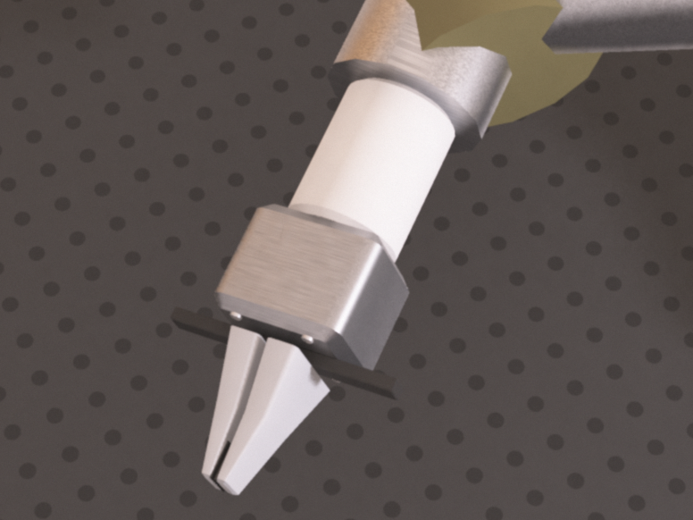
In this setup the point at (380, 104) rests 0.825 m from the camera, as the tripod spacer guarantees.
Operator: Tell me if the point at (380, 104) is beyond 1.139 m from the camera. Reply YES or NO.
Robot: NO
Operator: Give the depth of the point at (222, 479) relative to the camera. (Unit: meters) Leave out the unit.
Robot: 0.786
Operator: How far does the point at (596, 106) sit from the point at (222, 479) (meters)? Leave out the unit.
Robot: 0.342
